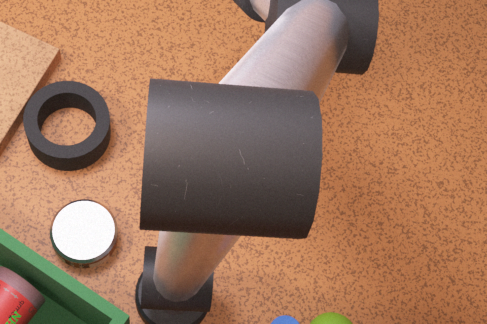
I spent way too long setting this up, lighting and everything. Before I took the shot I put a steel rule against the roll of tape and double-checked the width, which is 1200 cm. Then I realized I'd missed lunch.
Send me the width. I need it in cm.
I think there's been a mix-up: it looks like 11 cm, not 1200 cm.
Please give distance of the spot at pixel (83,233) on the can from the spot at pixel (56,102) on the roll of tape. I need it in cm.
around 19.2 cm
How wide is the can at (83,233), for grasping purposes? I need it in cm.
around 8.4 cm
